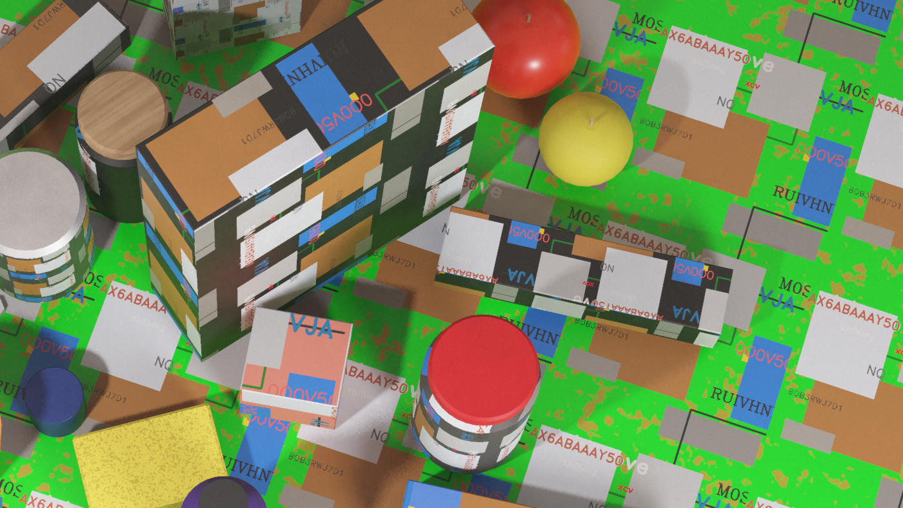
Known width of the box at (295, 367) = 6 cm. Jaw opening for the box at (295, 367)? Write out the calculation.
Real size = 6.0 cm (from the question)
No estimate is needed, so the answer is 6.0 cm.
